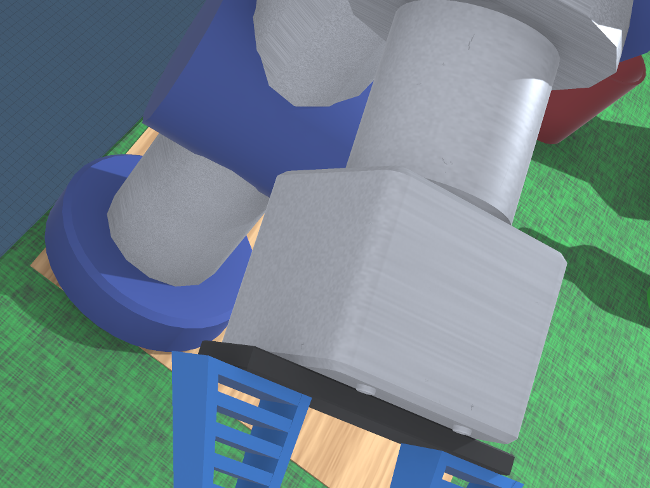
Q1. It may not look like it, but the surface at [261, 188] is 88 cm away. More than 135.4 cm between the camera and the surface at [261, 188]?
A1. No.

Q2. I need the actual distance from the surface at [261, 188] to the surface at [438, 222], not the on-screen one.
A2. 50 cm.

